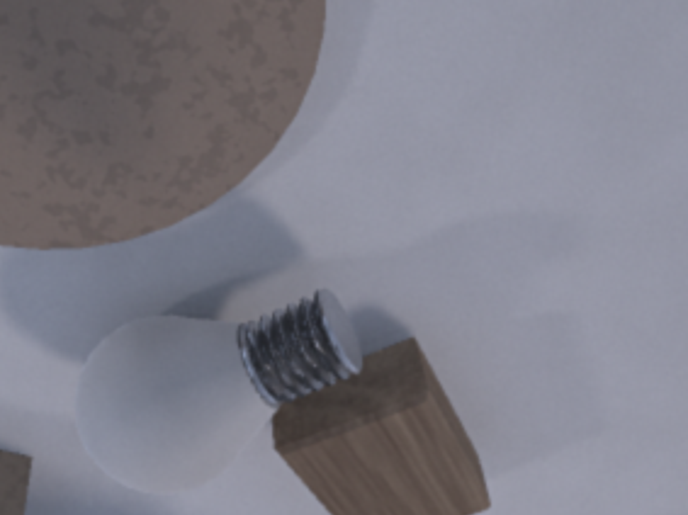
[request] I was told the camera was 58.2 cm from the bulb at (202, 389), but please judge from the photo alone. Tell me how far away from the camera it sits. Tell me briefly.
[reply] Looks like 14.7 cm.
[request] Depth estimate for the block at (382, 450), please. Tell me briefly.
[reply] The depth is 18 cm.
